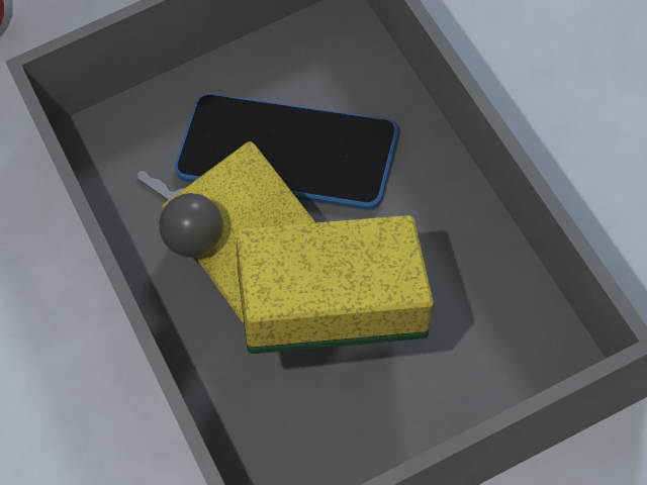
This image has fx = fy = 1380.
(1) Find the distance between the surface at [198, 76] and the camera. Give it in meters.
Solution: 0.985 m or so.
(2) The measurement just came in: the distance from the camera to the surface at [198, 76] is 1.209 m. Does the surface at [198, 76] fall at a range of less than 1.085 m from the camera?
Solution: No
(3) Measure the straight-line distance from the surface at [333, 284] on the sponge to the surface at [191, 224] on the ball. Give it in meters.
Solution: It comes to 0.125 m.
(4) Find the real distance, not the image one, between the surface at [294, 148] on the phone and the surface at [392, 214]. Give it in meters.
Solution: 0.102 m
